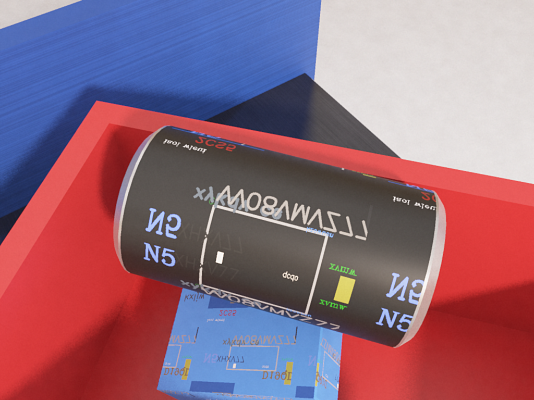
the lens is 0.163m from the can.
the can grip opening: 0.055m.
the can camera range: 0.163m.
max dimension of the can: 0.106m.
